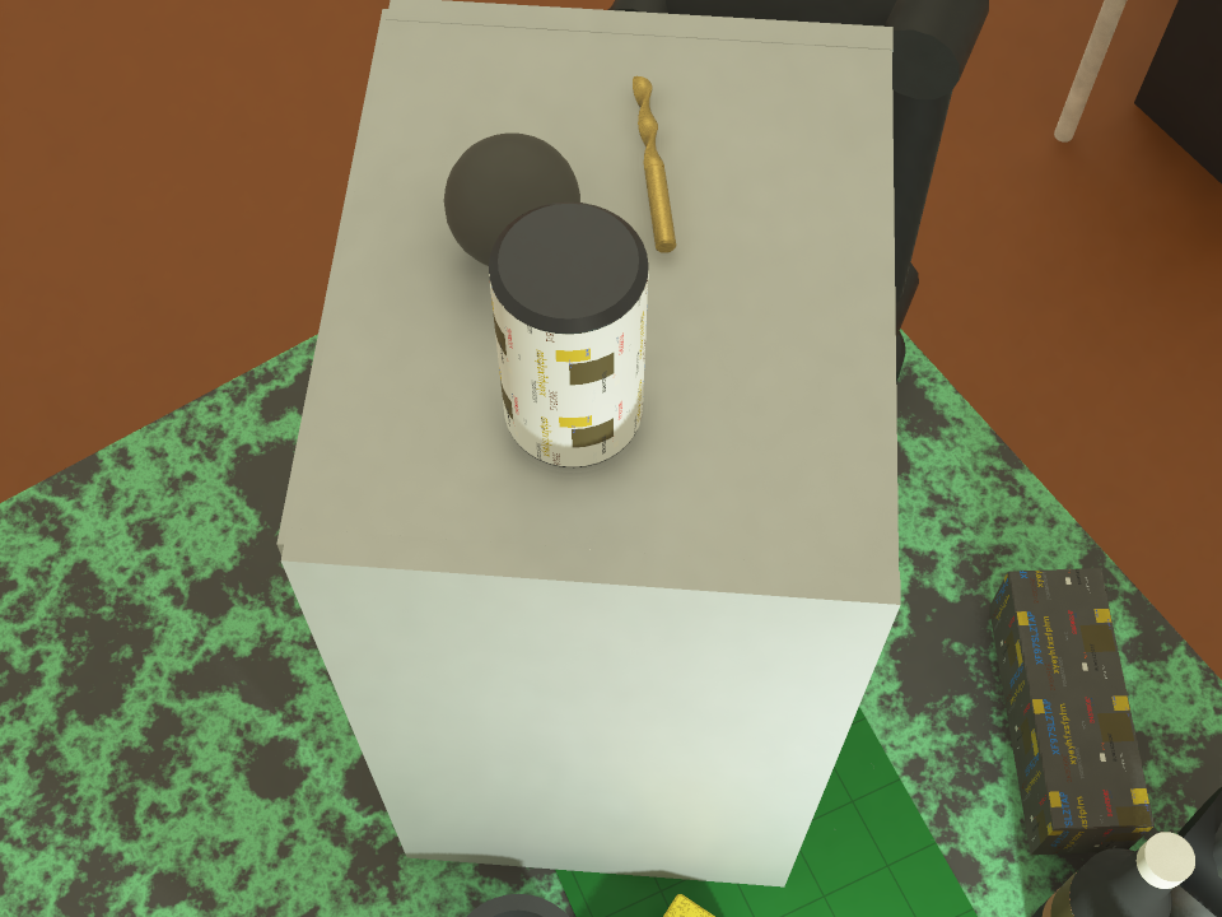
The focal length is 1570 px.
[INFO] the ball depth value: 0.737 m.
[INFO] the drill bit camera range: 0.81 m.
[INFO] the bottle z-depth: 0.977 m.
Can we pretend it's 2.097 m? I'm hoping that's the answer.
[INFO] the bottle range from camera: 0.977 m.
